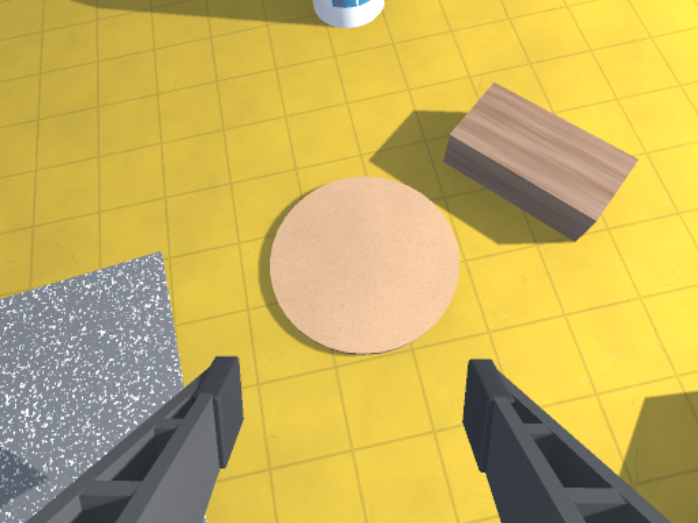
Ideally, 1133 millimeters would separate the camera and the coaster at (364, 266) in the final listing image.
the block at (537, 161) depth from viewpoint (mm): 224
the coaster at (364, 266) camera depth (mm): 233
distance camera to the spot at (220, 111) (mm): 279
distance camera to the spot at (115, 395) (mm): 219
